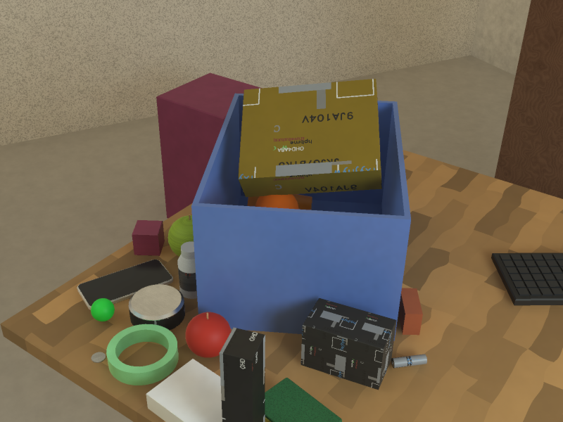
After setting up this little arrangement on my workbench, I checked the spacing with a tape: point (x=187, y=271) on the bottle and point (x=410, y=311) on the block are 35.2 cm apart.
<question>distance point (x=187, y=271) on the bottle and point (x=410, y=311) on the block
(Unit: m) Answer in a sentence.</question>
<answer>It comes to 0.352 m.</answer>
